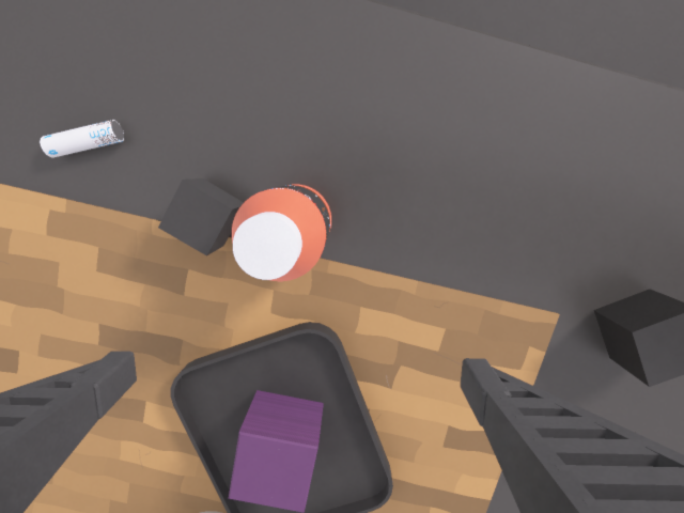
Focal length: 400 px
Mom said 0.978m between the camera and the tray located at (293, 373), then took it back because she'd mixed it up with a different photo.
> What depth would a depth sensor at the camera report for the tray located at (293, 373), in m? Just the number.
0.305
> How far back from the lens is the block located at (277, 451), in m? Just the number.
0.26
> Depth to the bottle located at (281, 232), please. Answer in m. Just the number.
0.18
